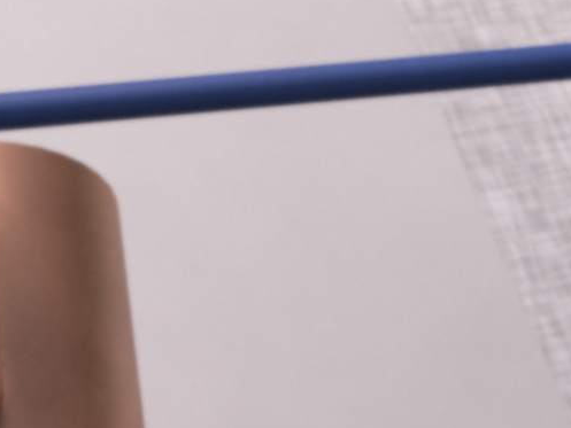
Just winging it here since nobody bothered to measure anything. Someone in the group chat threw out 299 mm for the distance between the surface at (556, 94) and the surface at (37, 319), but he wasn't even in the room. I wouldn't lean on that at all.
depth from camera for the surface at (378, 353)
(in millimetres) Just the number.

682

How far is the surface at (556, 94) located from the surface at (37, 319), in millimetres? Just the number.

238

